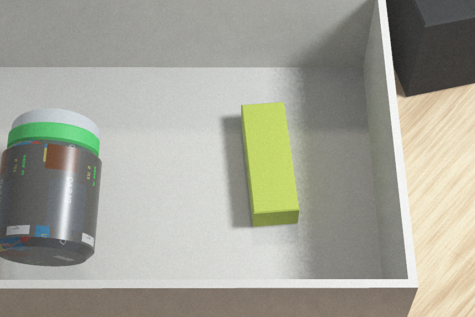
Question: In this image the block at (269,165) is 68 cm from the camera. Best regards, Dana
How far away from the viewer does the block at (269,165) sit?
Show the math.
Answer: Depth ≈ 68.0 cm (as stated)
There's nothing to calculate: the depth is 68.0 cm.
